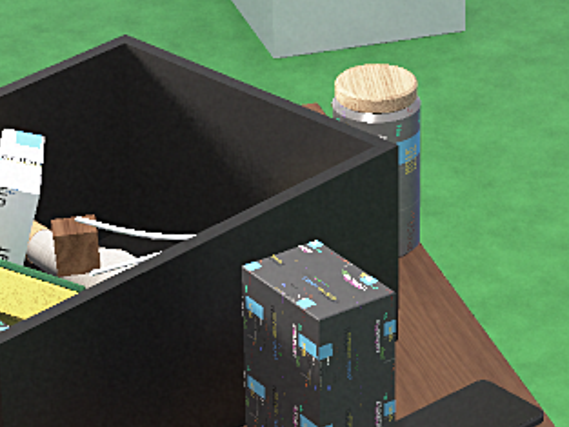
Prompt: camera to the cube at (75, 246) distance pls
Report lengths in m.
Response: Close to 2.25 m.

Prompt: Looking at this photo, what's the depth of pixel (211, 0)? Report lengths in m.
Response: 5.22 m.

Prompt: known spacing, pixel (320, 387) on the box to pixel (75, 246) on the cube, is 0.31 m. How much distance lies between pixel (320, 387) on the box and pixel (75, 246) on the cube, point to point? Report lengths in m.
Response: Based on your figure, 0.31 m.

